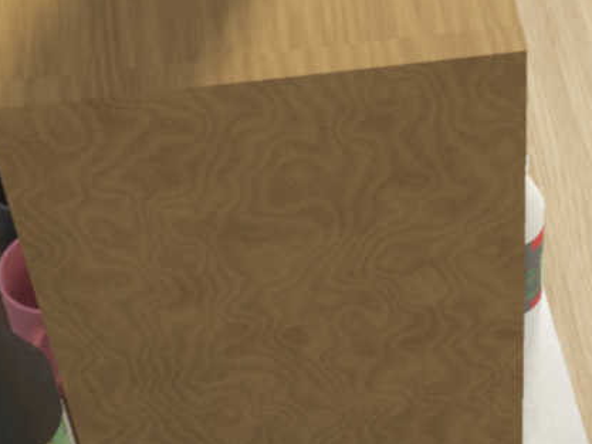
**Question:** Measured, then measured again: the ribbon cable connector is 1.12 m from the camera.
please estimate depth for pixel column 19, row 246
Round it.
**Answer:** 1.44 m

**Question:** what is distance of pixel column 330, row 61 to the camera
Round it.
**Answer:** 0.9 m

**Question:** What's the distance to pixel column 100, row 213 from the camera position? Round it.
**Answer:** 0.97 m

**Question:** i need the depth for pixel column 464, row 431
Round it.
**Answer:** 1.15 m

